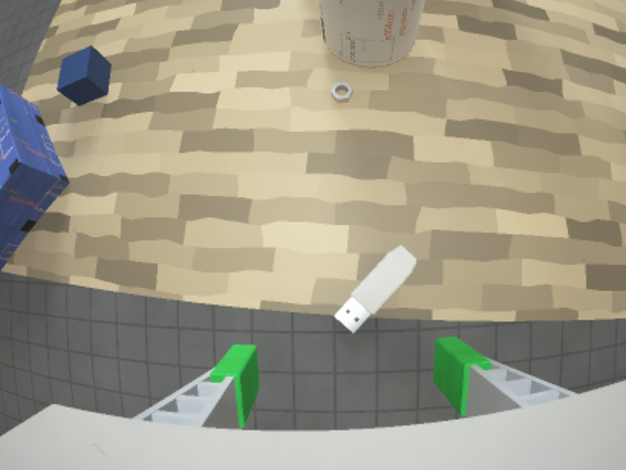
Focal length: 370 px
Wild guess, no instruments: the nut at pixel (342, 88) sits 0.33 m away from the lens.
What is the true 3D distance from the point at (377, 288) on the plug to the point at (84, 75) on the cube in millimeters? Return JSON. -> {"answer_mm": 203}
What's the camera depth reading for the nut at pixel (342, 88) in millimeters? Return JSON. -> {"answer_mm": 181}
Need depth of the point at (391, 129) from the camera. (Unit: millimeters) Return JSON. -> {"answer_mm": 178}
